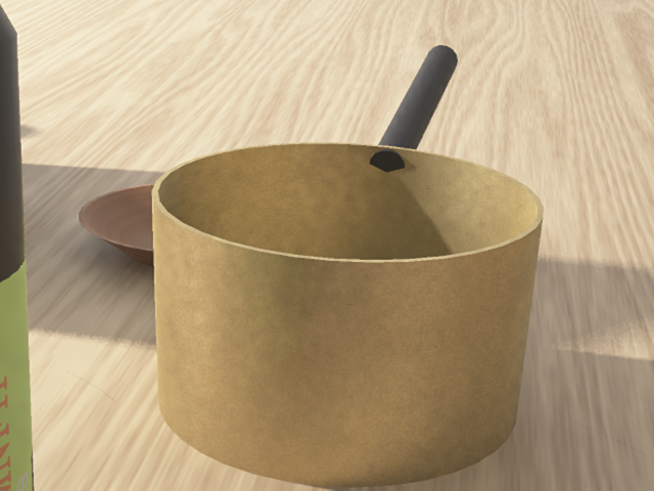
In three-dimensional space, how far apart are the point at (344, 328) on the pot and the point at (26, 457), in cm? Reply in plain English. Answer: Around 17.4 cm, point to point.
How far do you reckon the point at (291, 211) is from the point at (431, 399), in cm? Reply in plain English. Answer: Close to 19.6 cm.
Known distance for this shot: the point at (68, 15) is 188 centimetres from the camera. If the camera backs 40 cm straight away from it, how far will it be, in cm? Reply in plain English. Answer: It works out to 228 cm.
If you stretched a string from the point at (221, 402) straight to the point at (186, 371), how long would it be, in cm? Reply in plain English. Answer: Straight line: 2.8 cm.
